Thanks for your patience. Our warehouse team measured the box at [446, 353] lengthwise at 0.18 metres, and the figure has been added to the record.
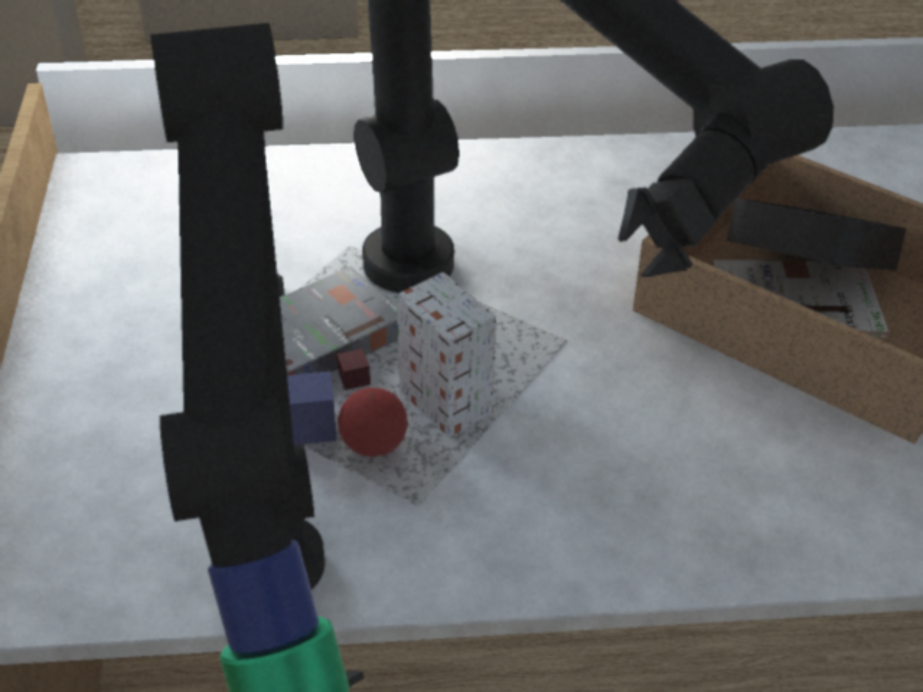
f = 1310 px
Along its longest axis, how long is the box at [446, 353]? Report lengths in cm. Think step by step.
True size ≈ 18.0 cm, as given
There's nothing to calculate: the length is 18.0 cm.
